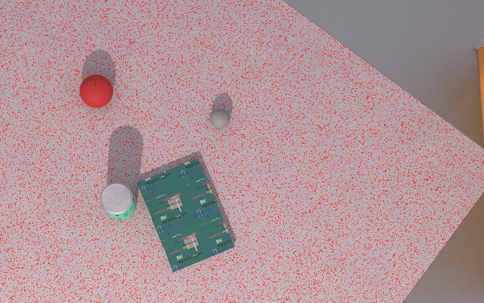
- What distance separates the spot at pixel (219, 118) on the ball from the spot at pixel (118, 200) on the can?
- Around 0.28 m, point to point.
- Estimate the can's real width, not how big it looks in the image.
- It measures about 0.06 m.
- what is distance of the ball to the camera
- The camera is 2.76 m from the ball.
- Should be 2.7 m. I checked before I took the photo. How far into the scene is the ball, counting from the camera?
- 2.7 m.
